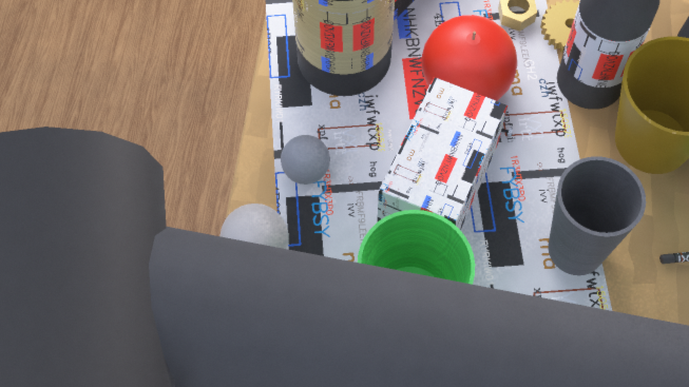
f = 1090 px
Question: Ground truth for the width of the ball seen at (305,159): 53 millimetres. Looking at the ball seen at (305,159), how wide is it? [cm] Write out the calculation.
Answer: True span = 5.3 cm (from the question)
So the width is 5.3 cm.
